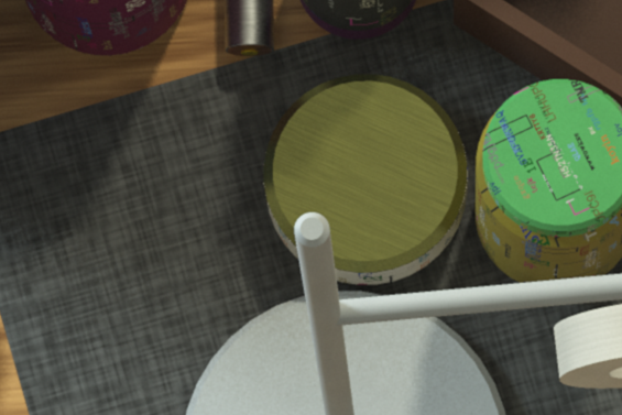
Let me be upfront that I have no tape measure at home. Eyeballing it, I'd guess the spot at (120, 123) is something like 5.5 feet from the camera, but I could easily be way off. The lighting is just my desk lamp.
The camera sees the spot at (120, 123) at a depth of 6.5 feet.
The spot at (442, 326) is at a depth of 6.3 feet.
